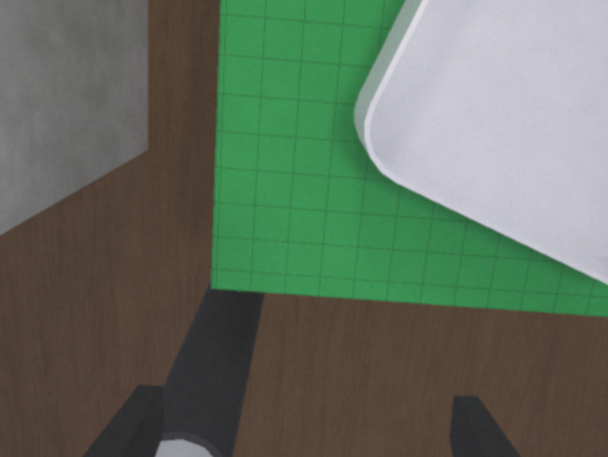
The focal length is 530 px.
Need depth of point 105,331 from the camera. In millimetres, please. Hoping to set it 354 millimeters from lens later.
1197
